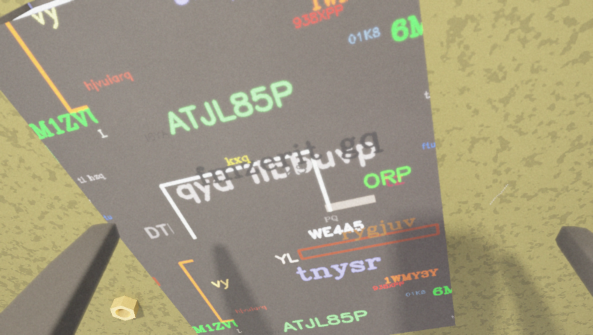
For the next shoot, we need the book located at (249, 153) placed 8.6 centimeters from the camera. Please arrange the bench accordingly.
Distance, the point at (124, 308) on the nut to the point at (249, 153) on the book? It comes to 15.3 centimeters.
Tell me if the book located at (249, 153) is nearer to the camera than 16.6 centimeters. Yes.
